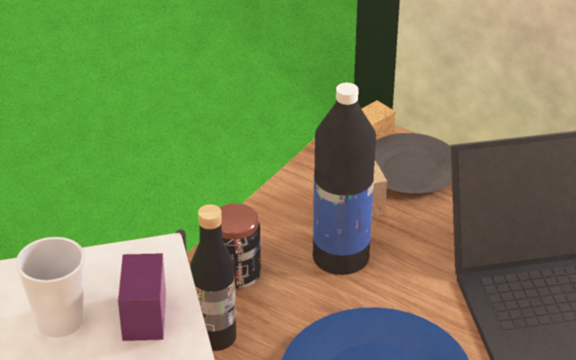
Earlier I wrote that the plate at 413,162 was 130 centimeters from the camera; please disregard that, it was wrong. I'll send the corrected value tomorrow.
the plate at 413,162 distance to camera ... 213 centimeters.
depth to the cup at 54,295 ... 134 centimeters.
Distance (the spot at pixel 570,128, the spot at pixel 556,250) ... 39 centimeters.
